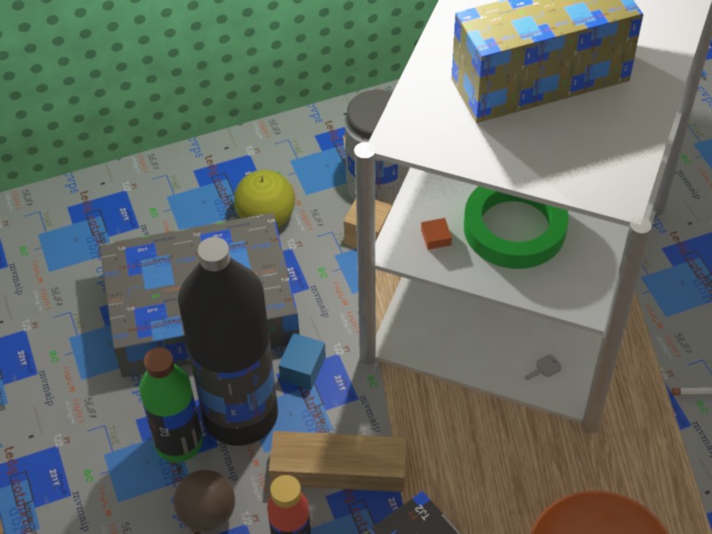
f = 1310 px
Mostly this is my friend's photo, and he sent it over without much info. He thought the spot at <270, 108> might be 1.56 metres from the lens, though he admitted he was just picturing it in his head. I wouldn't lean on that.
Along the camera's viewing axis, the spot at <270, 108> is 1.92 metres out.
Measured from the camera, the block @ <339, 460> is 1.45 metres away.
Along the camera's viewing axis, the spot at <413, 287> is 1.62 metres out.
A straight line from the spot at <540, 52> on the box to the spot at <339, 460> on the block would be 0.5 metres long.
